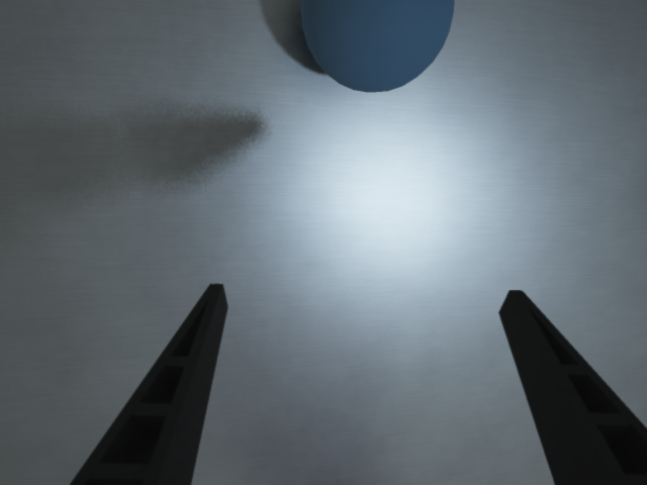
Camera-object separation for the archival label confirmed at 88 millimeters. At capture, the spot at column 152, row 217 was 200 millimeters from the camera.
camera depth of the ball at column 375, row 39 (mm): 139
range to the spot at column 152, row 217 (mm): 200
